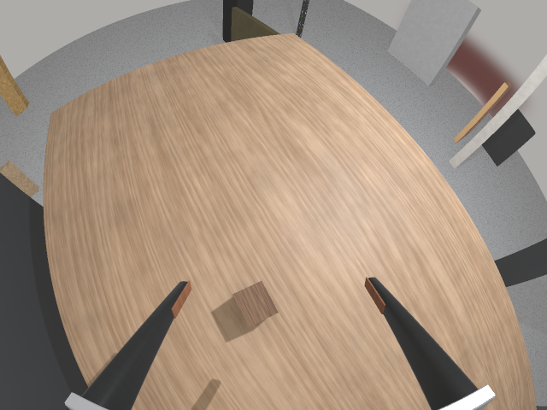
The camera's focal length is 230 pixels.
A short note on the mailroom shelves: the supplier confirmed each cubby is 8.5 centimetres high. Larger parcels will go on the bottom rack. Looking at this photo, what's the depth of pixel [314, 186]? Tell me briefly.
Close to 31.8 centimetres.
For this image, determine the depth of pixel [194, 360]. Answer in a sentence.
Its depth is about 20.6 centimetres.
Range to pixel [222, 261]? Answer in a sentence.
The depth is 26 centimetres.
